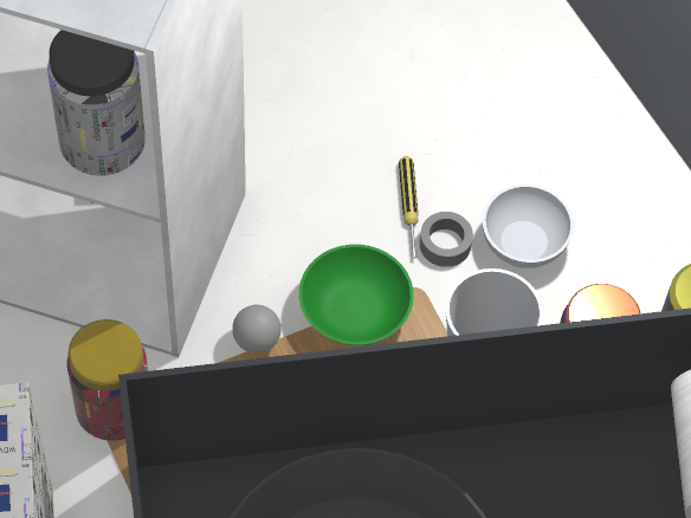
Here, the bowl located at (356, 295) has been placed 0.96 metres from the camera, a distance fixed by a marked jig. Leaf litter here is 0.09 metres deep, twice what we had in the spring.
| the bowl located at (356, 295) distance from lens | 0.96 metres |
